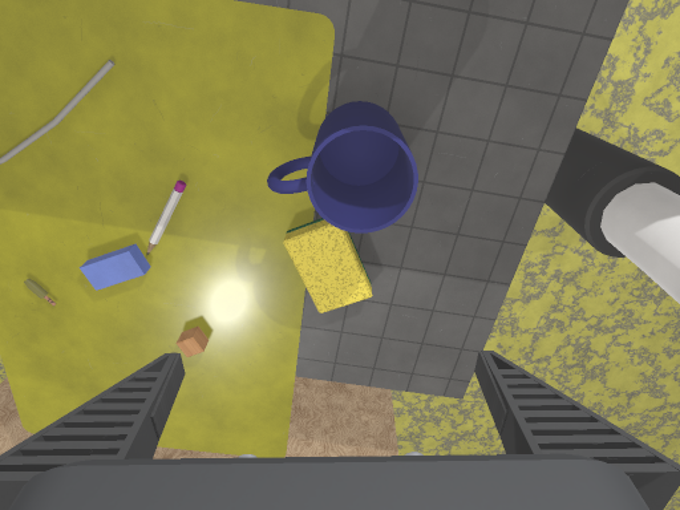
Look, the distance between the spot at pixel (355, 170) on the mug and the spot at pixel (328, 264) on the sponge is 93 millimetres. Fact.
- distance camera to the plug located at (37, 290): 457 millimetres
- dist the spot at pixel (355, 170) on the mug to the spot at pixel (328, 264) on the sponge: 93 millimetres
